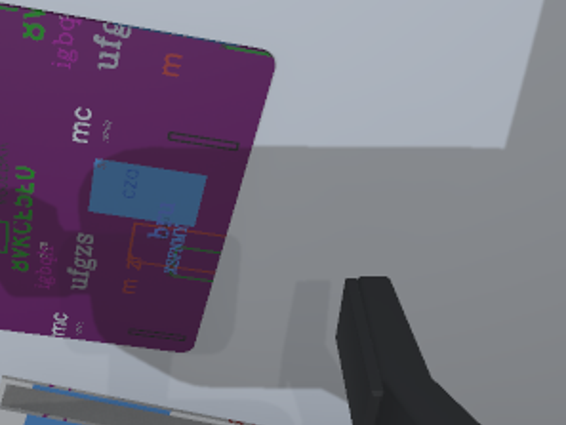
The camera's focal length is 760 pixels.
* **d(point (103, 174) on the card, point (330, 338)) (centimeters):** 7.3
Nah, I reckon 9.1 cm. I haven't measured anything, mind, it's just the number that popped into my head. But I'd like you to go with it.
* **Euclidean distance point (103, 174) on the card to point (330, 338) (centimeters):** 7.3
